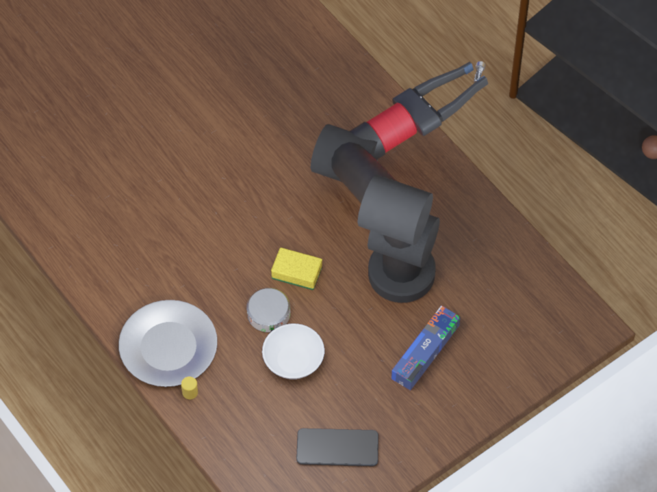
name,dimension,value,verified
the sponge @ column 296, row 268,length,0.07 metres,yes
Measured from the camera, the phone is 3.03 metres away.
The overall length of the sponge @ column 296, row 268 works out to 0.07 metres.
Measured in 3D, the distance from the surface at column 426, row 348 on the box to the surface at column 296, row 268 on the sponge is 0.23 metres.
